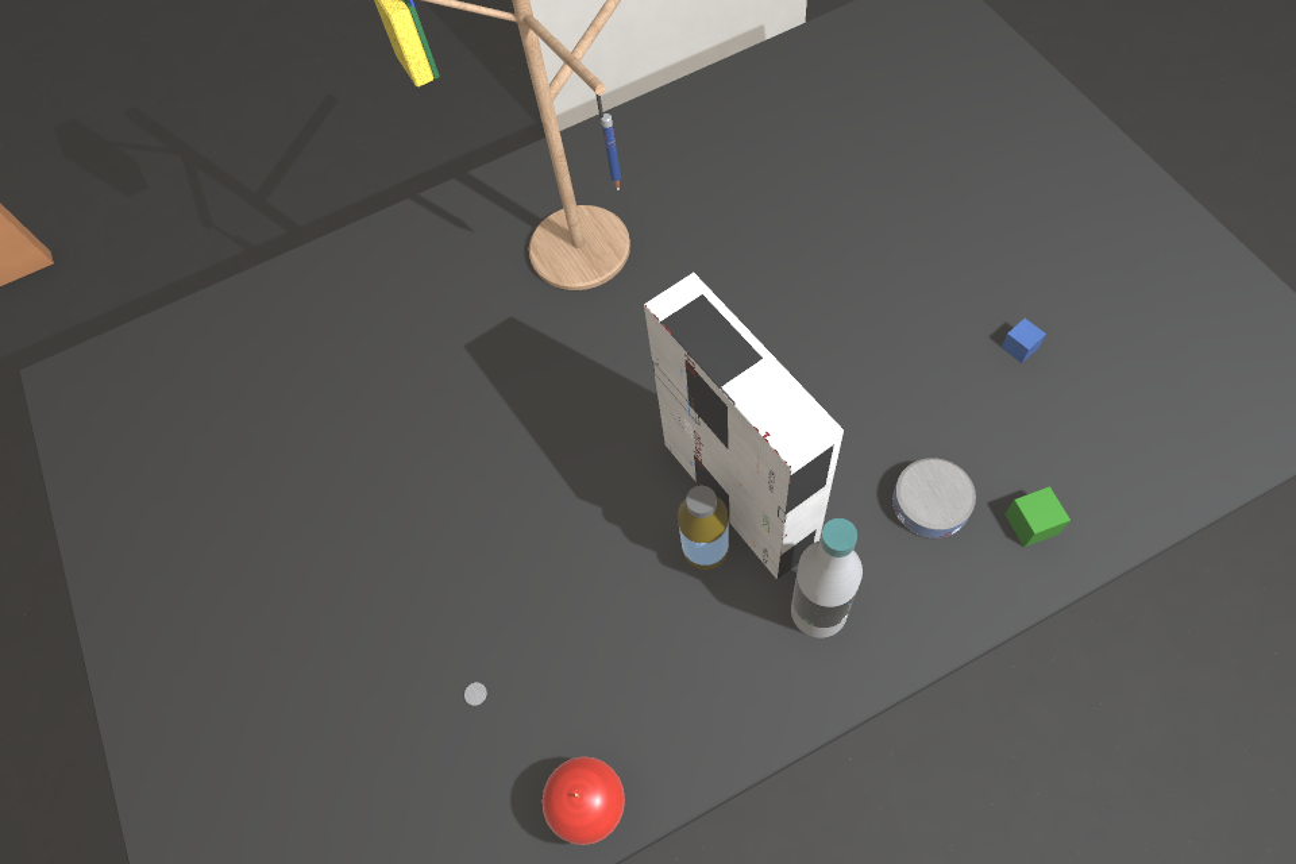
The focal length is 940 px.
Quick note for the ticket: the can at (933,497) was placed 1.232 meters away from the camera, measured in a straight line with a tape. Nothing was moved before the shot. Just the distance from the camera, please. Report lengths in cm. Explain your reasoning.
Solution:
Depth = 123.2 cm, as given
There's nothing to calculate: the depth is 123.2 cm.
